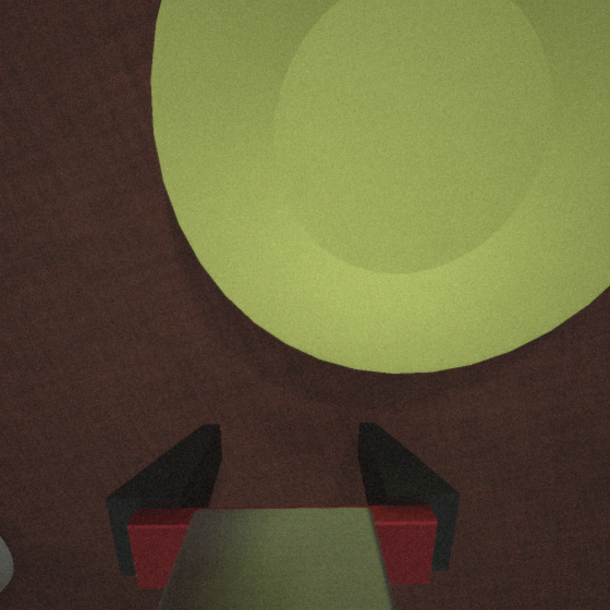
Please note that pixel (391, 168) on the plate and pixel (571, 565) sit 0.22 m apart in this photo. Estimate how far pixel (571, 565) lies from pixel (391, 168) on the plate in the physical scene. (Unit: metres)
0.22 m.
